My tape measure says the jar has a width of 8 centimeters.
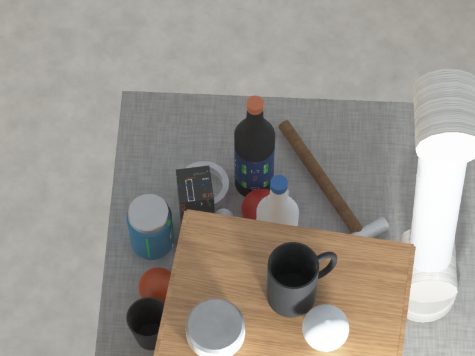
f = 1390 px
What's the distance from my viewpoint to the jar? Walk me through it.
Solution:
True span = 8.0 cm (your figure)
Edge pixels: (128, 230), (172, 223)
Span in pixels = √((172 − 128)² + (230 − 223)²) = 45 px
Depth = focal length × true span ÷ span in pixels = 1390 × 8.0 ÷ 45 = 247.1 cm
